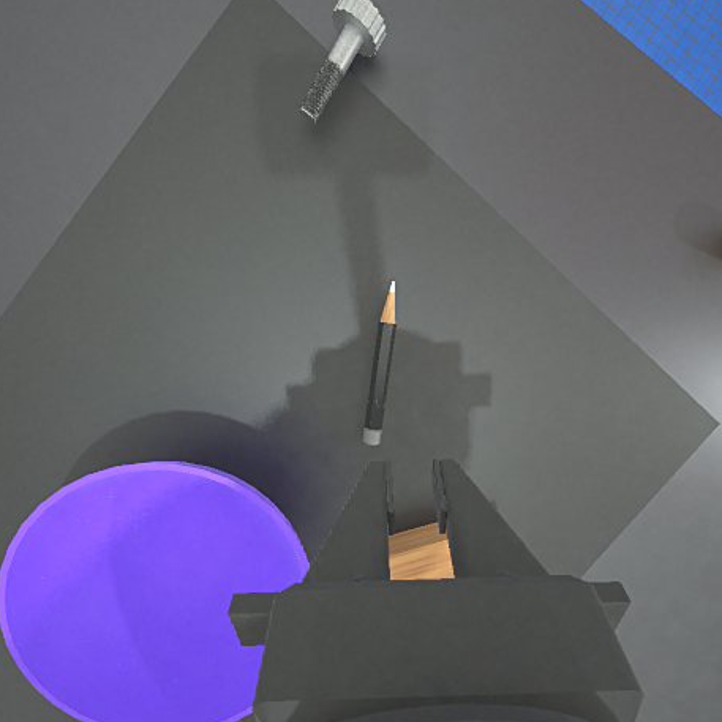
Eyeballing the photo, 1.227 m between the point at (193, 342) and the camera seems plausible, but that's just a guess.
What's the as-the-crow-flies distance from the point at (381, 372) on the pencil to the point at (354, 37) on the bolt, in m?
0.153
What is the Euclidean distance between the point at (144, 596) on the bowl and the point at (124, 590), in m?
0.011
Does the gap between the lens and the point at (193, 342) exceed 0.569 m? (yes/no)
no
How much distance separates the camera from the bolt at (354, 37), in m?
0.195
